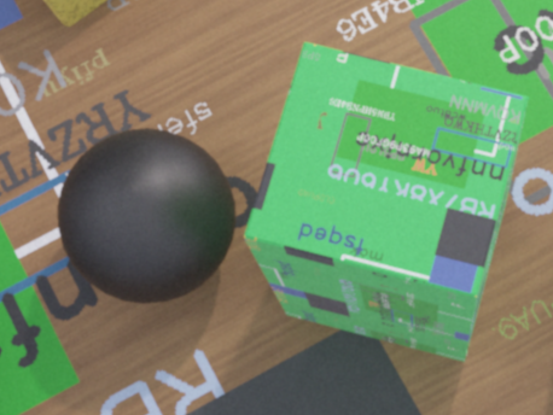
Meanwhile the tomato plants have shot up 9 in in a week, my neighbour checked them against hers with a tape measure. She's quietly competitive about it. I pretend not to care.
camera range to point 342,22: 21 in.
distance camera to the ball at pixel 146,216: 18 in.
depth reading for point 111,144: 19 in.
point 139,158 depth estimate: 18 in.
